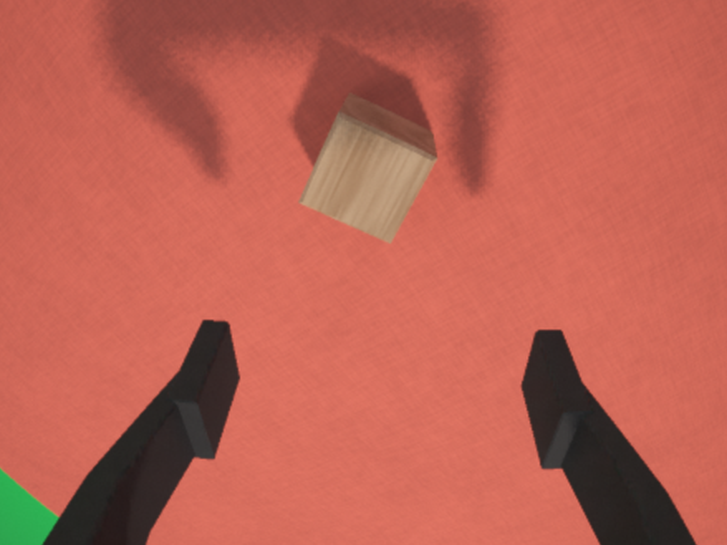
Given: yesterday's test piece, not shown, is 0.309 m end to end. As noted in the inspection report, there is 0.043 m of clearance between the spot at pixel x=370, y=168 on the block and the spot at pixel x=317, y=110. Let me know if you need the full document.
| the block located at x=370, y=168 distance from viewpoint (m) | 0.162 |
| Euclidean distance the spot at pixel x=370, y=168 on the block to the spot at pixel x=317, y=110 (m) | 0.043 |
